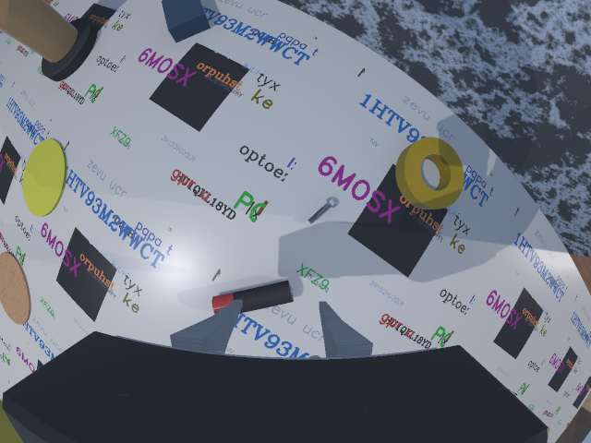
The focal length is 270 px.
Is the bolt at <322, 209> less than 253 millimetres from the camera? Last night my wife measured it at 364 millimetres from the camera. No.
